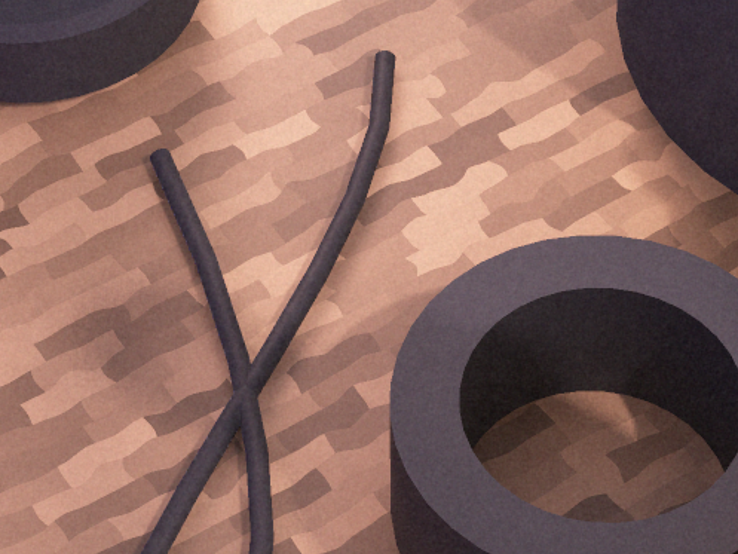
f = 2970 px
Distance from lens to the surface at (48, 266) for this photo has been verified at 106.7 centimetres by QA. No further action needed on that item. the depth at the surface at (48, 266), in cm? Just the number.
106.7
